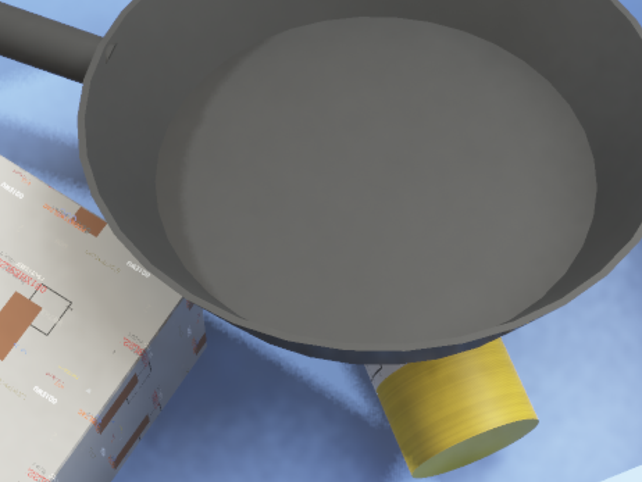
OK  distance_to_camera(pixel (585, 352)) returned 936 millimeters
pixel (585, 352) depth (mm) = 936
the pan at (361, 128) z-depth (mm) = 874
